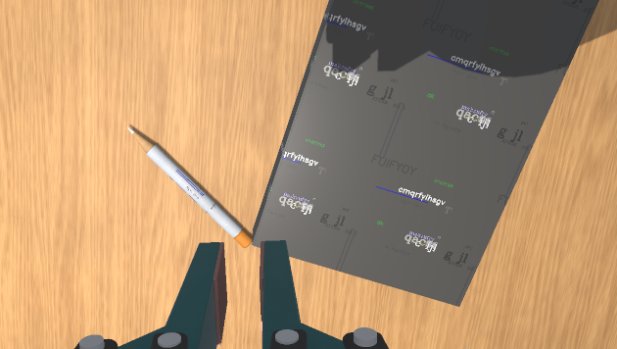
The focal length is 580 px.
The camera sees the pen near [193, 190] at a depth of 15.3 inches.
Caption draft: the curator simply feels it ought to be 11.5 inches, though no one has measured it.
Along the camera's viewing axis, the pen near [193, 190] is 15.3 inches out.
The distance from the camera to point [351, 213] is 14.8 inches.
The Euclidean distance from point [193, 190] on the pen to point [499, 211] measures 7.9 inches.
